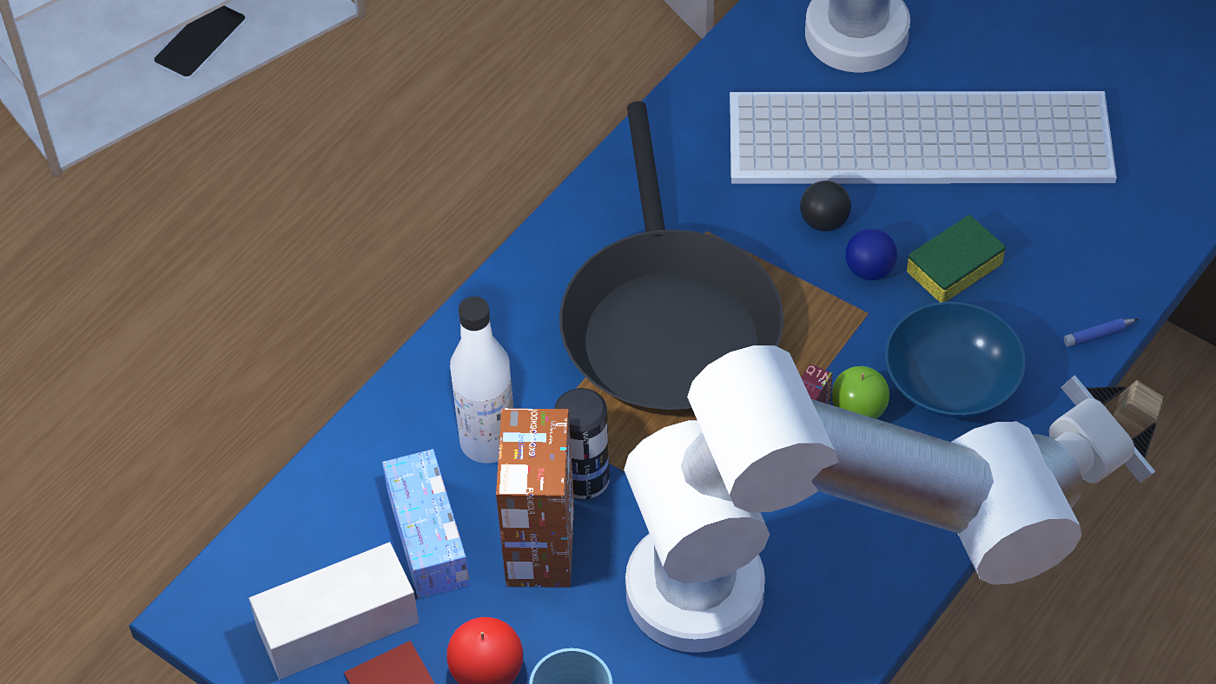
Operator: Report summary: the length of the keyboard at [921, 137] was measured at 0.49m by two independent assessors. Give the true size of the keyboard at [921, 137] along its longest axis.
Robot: 0.49m
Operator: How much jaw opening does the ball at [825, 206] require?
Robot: 0.06m
